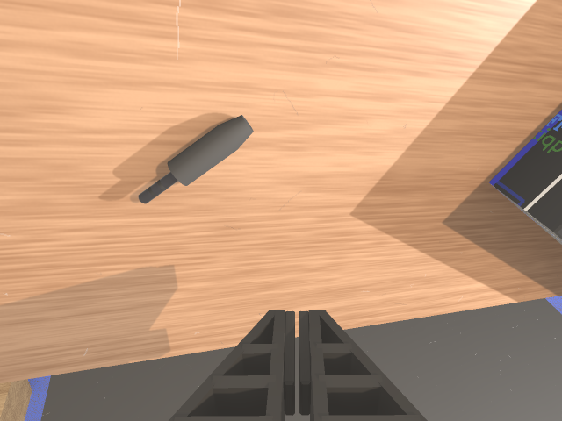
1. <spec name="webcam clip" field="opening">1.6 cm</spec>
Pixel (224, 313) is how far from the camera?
approx. 16.2 cm
